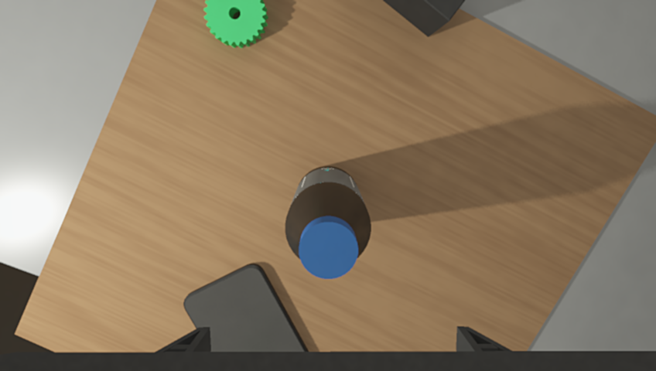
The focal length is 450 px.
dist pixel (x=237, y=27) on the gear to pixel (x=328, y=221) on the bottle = 189 mm.
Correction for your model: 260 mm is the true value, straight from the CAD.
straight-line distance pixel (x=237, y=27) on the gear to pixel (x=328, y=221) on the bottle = 260 mm.
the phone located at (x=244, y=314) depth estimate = 524 mm.
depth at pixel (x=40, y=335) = 539 mm.
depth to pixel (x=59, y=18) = 486 mm.
